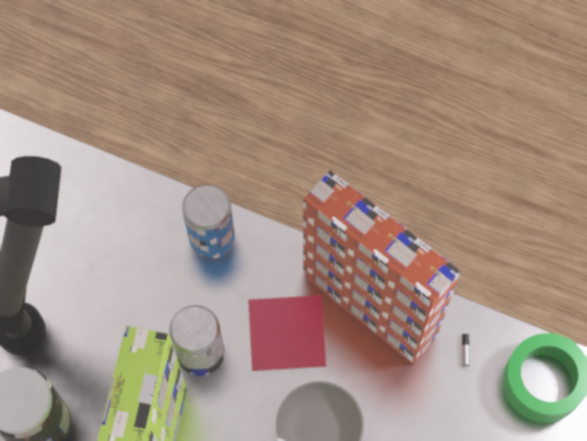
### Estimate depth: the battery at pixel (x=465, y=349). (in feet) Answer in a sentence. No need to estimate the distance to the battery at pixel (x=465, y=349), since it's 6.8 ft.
The distance from the camera to the battery at pixel (x=465, y=349) is 6.8 ft.

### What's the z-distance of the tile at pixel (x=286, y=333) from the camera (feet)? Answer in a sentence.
The range from the camera to the tile at pixel (x=286, y=333) is 6.9 ft.

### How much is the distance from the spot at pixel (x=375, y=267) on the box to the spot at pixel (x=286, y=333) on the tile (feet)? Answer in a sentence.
From the spot at pixel (x=375, y=267) on the box to the spot at pixel (x=286, y=333) on the tile it is 1 ft.

